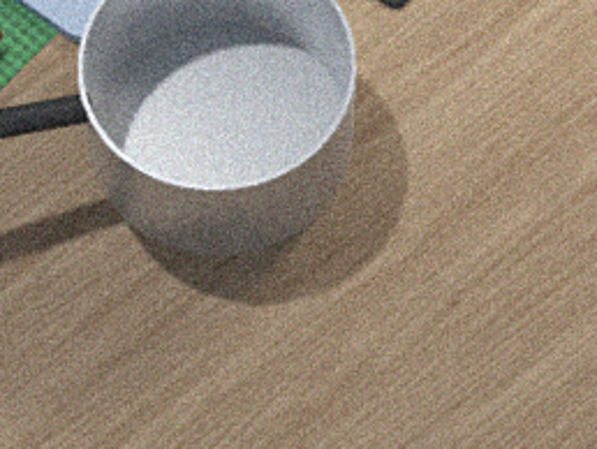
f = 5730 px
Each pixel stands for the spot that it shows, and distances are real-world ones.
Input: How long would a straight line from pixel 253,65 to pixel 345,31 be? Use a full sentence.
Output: The 3D distance between pixel 253,65 and pixel 345,31 comes to 0.13m.
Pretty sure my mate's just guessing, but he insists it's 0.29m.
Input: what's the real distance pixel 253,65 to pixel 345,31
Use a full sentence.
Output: The direct distance between pixel 253,65 and pixel 345,31 works out to 0.13m.
